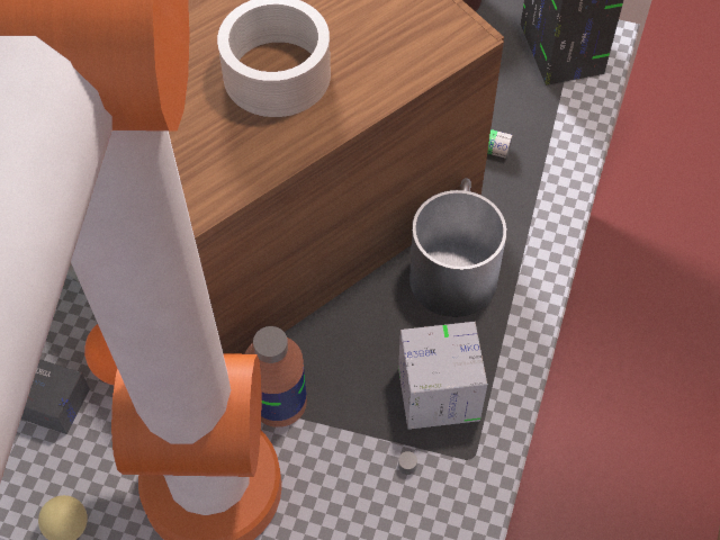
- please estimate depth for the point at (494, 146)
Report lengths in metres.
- It's about 1.286 m away.
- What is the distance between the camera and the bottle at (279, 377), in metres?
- I'd say 1.061 m.
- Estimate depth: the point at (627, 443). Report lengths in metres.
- Depth: 1.915 m.
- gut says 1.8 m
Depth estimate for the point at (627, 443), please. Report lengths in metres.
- I'd estimate 1.915 m.
